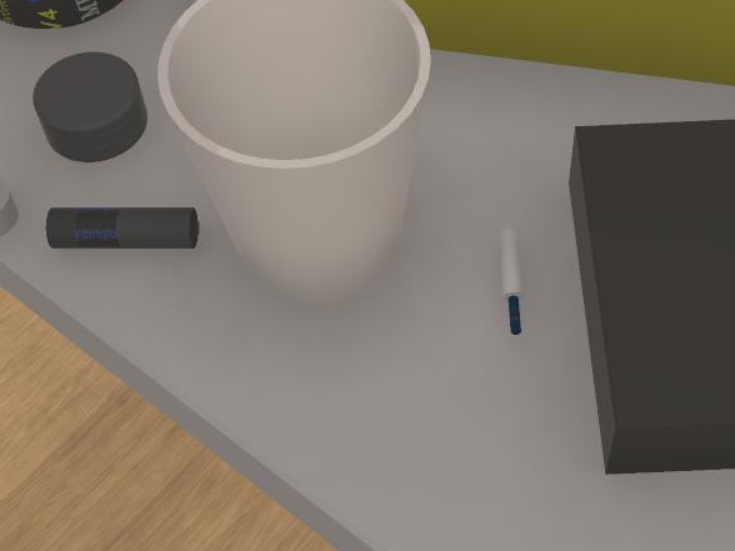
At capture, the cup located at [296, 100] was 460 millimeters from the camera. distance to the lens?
460 millimeters

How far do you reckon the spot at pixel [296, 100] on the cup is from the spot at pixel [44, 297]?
111 millimeters

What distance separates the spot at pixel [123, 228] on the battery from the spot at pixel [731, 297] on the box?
203 millimeters

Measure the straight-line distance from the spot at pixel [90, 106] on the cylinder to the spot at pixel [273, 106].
72 millimeters

